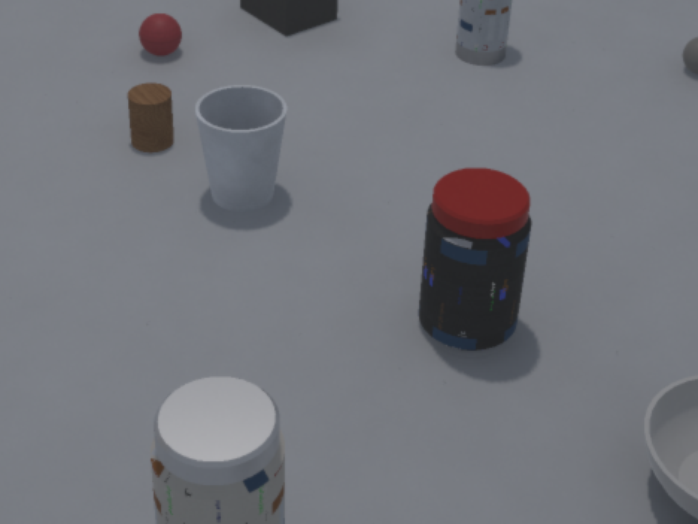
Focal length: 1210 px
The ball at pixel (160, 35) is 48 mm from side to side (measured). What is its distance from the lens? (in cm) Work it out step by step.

Real size = 4.8 cm (as stated)
Opposite edges: (145, 19), (175, 49)
Size in pixels = sqrt((175 - 145)**2 + (49 - 19)**2) = 42 px
Distance from the camera = focal length * real size / size in pixels = 1210 * 4.8 / 42 = 138.3 cm
